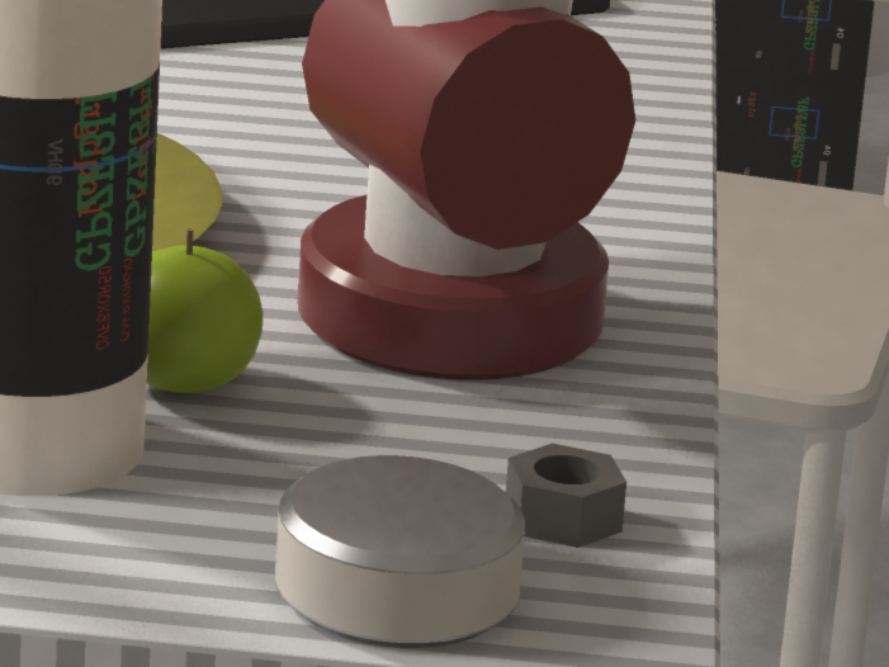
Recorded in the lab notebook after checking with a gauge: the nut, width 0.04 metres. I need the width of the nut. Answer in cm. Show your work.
Actual size ~ 4.0 cm (given)
Answer: 4.0 cm
